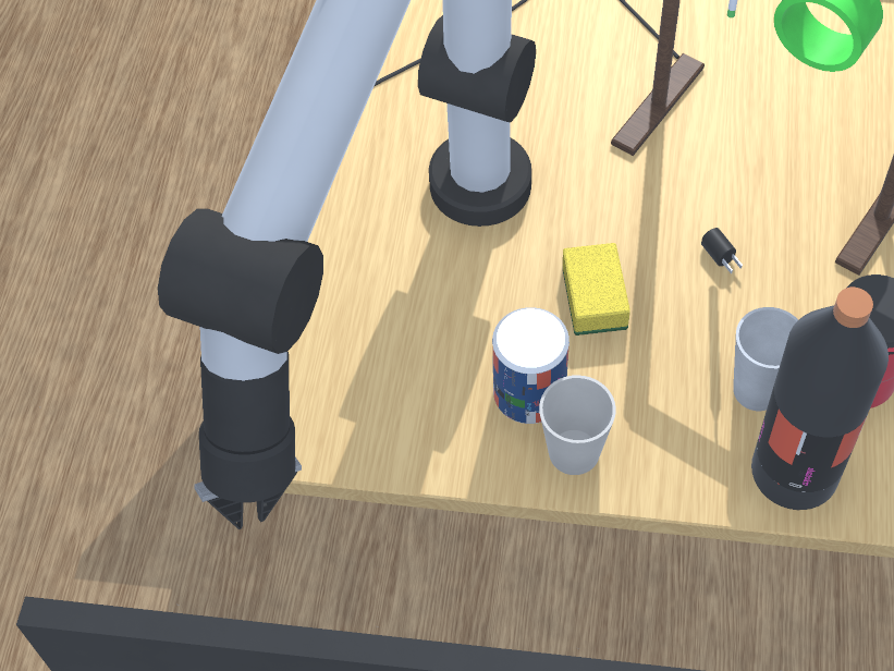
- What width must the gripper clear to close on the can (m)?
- 0.07 metres.
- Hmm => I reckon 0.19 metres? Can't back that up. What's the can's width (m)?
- 0.07 metres.
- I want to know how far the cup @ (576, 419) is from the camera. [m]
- 1.5 metres.
